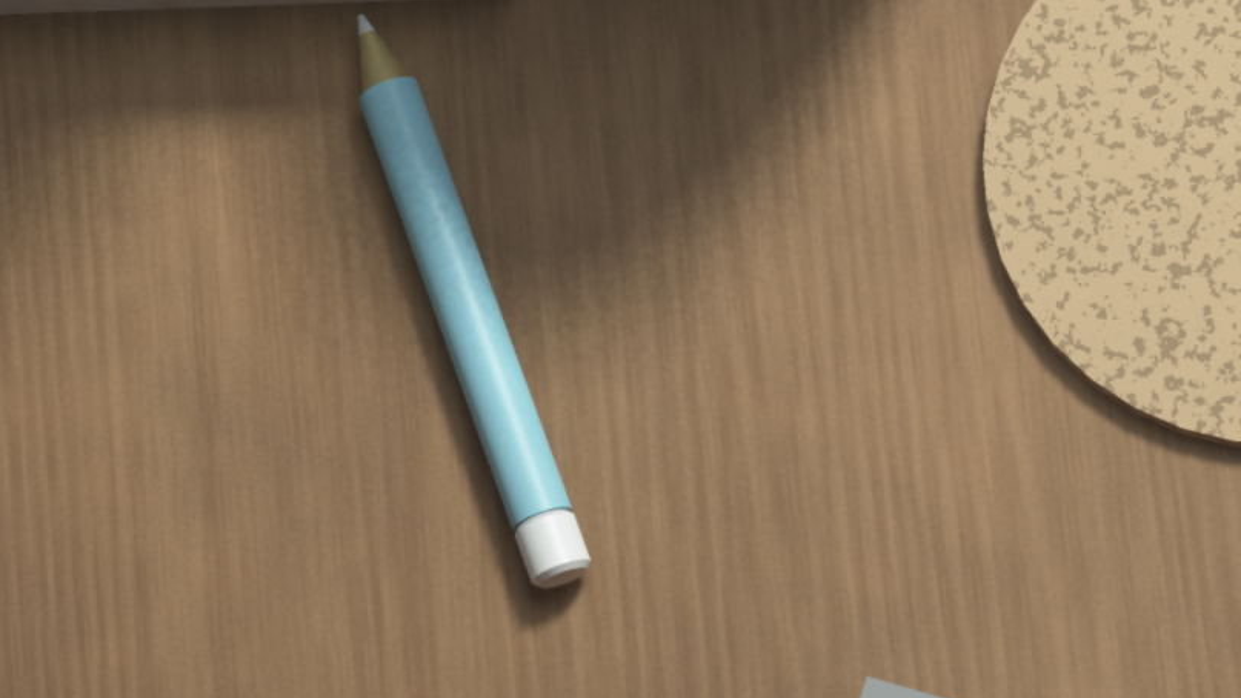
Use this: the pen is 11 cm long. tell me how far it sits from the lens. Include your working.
Actual size ≈ 11.0 cm (given)
Opposite edges: (359, 15), (565, 583)
Size in the image = √((565 − 359)² + (583 − 15)²) = 604 px
Focal length ≈ 4990 px
Distance = focal length × actual size / size in the image = 4990 × 11.0 / 604 = 90.9 cm
